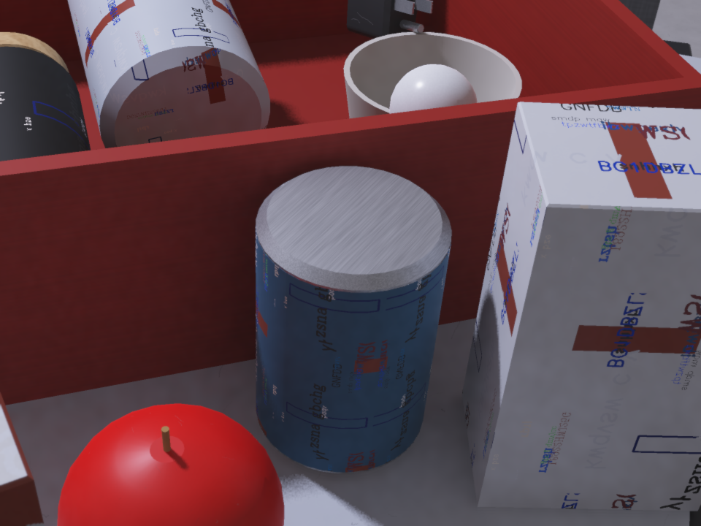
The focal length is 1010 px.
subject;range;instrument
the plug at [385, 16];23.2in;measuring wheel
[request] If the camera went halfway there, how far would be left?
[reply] 11.6in
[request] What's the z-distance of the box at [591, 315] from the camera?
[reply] Around 14.7in
